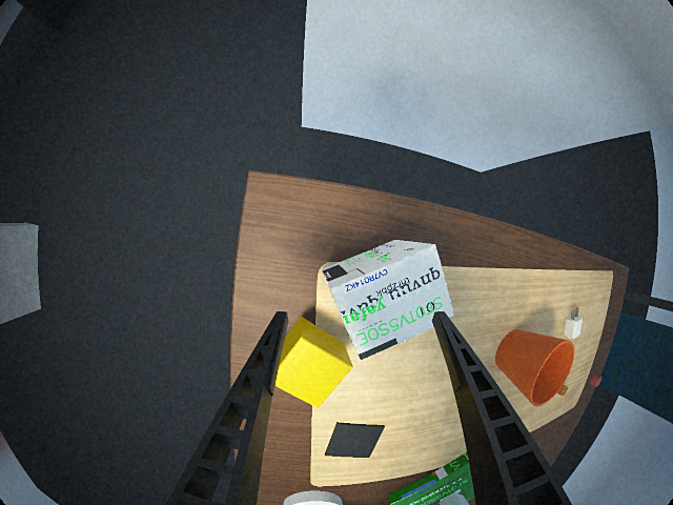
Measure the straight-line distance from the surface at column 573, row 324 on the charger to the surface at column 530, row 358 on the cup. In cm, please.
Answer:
approx. 16.9 cm
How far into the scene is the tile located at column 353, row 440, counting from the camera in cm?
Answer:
approx. 24.9 cm
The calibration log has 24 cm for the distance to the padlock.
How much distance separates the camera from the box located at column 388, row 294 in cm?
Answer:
approx. 15.9 cm
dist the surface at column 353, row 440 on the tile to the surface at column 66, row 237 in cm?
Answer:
approx. 150.2 cm
